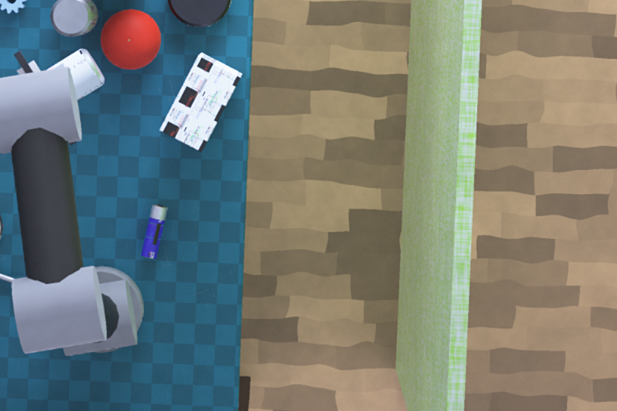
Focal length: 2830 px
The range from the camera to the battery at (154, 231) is 3.77 m.
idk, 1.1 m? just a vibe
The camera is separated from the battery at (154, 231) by 3.77 m.
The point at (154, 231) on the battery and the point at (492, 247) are 1.02 m apart.
